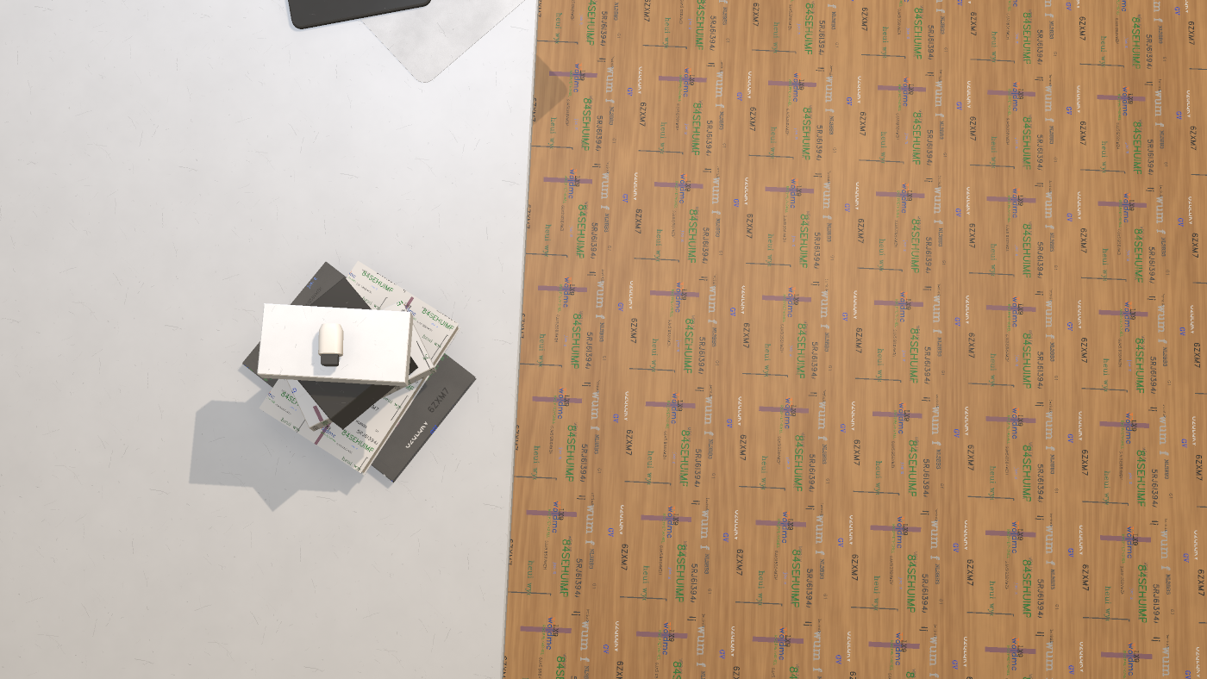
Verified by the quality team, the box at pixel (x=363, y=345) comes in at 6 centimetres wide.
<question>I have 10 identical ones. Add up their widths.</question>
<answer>That comes to 60 centimetres.</answer>
